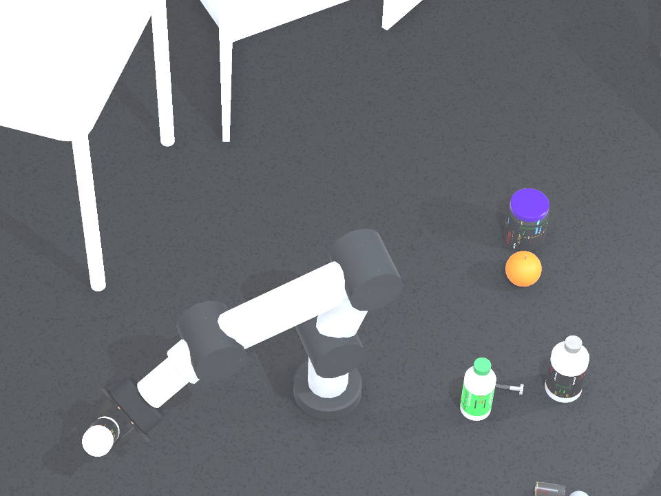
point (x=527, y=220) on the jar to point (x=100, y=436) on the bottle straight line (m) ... 0.91
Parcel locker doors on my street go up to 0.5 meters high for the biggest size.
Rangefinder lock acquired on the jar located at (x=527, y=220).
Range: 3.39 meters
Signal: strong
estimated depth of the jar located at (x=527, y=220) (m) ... 3.39
